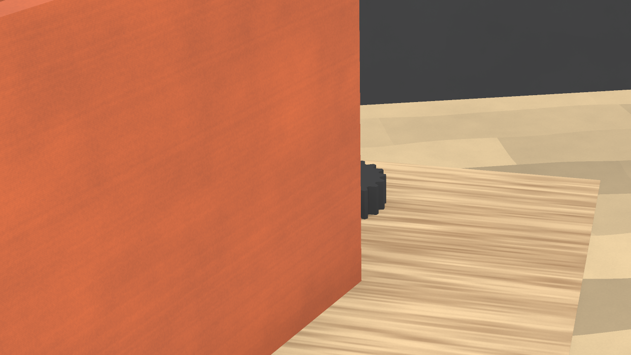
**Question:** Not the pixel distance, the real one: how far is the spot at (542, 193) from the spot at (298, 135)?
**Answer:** ~20.6 centimeters

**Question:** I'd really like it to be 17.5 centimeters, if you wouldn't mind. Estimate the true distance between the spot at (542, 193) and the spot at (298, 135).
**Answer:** ~20.6 centimeters

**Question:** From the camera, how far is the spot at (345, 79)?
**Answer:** ~50.3 centimeters

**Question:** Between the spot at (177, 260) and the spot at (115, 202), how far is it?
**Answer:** ~4.4 centimeters

